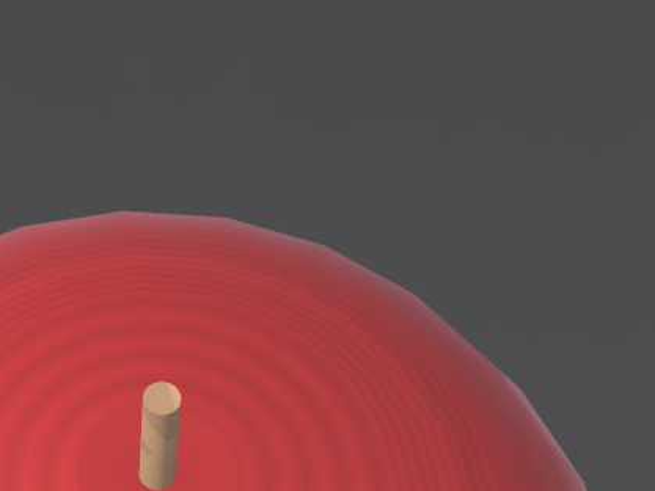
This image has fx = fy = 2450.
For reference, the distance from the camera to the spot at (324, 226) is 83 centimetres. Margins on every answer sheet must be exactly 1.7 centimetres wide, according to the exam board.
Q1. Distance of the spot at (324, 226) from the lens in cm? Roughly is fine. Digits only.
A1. 83

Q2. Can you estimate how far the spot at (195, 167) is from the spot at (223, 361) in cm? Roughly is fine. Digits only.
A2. 71

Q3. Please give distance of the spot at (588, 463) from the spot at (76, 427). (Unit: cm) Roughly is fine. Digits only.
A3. 67

